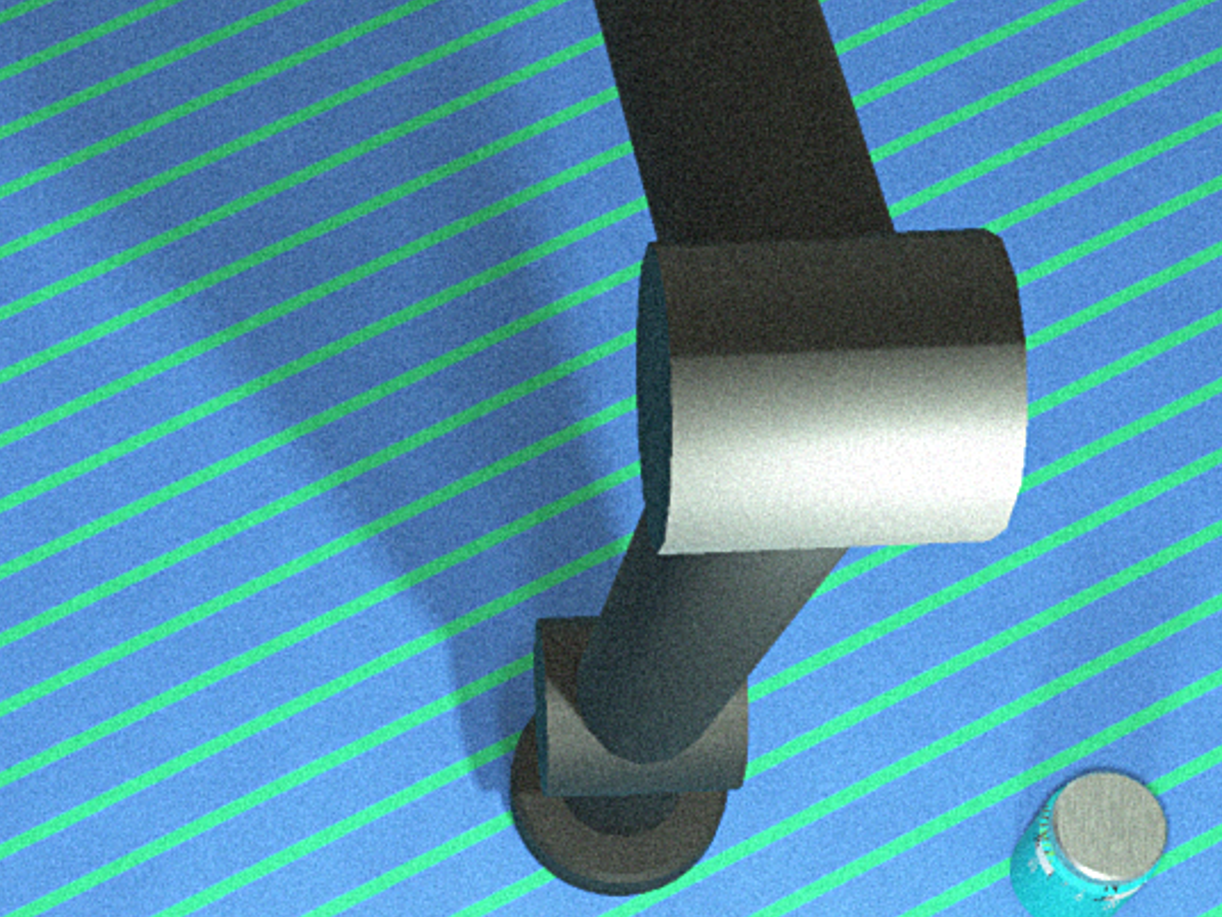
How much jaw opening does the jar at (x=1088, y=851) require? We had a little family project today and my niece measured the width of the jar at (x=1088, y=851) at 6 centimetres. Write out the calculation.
True span = 6.0 cm (your figure)
There's nothing to calculate: the width is 6.0 cm.
